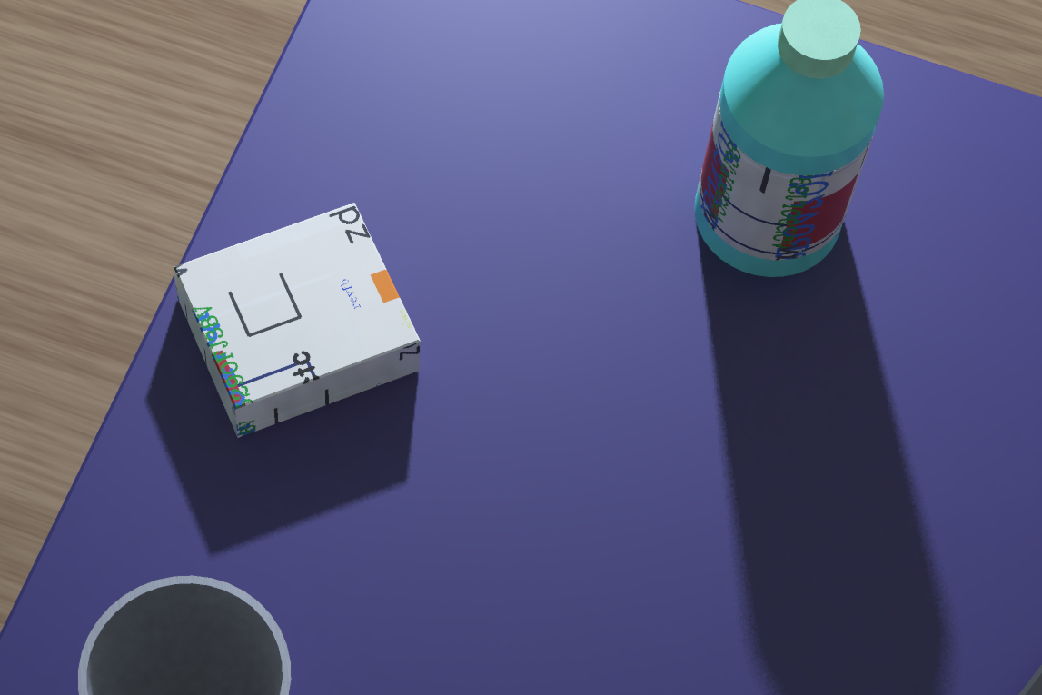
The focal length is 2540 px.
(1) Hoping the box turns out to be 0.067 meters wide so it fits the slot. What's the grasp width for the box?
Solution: 0.084 meters.
